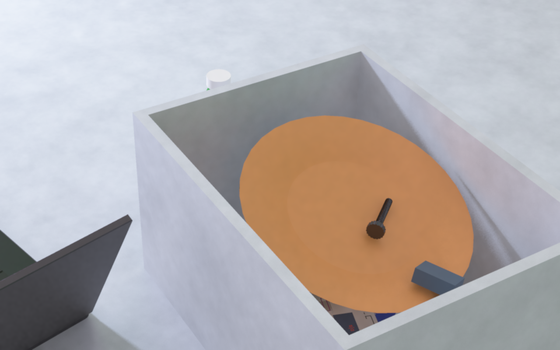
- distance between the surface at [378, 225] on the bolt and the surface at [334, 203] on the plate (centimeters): 5.6
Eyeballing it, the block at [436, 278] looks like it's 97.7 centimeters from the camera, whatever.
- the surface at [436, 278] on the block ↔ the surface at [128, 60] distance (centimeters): 78.7
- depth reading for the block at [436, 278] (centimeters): 99.3
